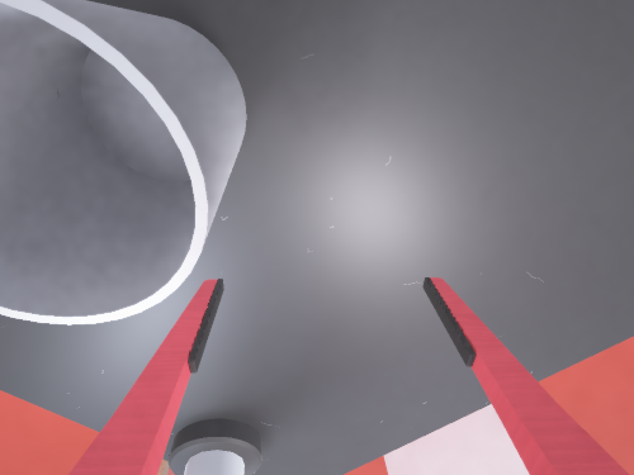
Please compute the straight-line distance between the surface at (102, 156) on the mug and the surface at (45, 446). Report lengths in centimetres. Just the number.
215.6
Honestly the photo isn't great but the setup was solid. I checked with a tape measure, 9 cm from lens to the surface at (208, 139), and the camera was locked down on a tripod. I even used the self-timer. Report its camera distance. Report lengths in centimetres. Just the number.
9
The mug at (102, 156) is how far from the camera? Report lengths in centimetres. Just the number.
17.1
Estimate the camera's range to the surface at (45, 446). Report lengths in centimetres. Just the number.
159.9
